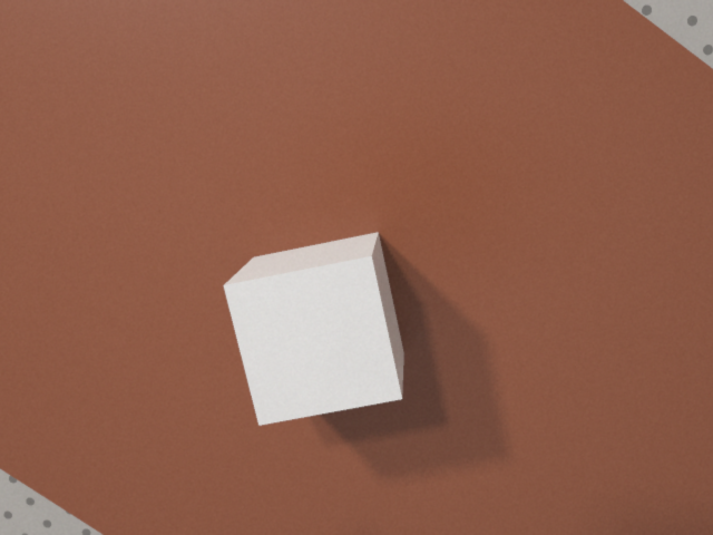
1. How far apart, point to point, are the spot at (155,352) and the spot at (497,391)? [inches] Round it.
~4 in
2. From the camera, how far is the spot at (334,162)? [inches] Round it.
~8 in
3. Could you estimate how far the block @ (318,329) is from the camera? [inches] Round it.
~7 in
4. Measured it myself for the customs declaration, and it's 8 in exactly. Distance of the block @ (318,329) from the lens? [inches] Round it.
8 in
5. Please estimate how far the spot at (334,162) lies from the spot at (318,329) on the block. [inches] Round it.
~2 in
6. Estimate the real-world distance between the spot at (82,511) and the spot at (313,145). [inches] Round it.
~6 in
